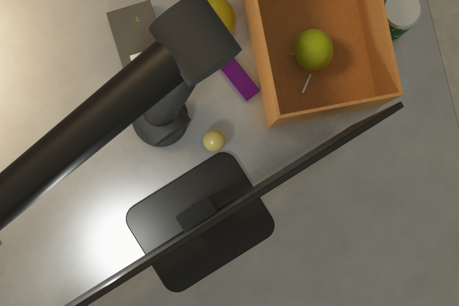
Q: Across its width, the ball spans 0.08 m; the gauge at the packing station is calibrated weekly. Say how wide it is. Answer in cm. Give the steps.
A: True size ~ 8.0 cm (your figure)
Answer: 8.0 cm
